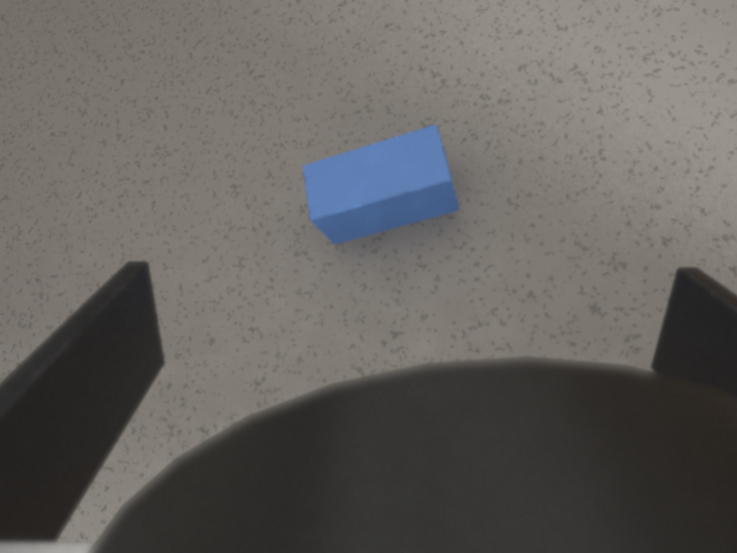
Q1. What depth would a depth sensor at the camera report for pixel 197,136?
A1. 295 mm

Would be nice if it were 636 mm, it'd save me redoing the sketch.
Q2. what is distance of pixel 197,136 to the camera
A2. 295 mm

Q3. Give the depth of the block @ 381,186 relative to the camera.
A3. 219 mm

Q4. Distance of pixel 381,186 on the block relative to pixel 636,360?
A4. 118 mm

